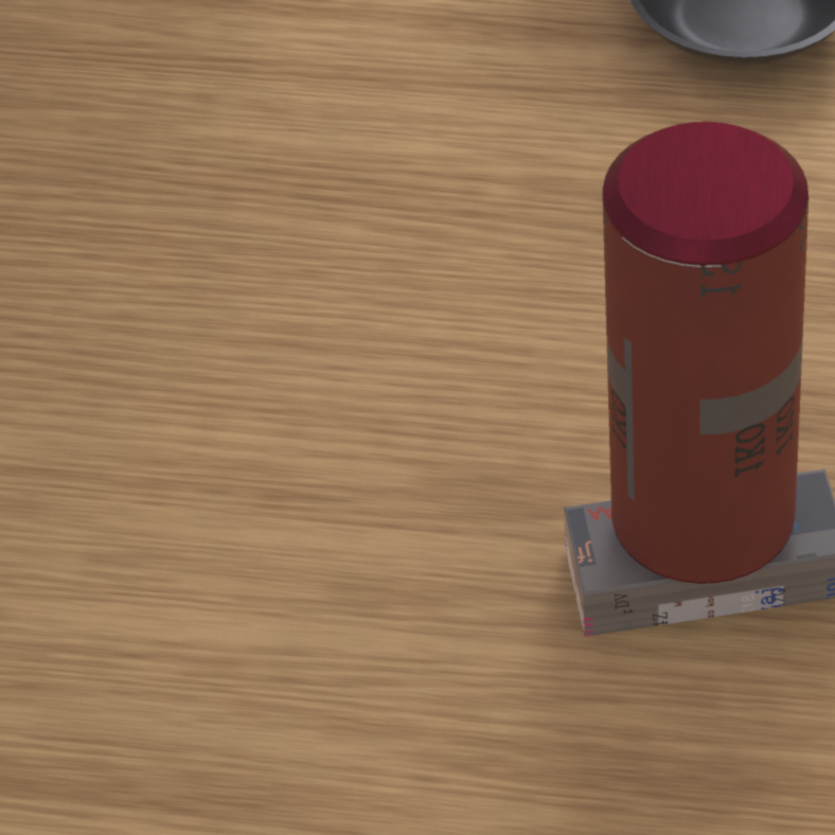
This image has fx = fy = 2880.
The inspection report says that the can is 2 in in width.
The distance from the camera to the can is 28.9 in.
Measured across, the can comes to 2 in.
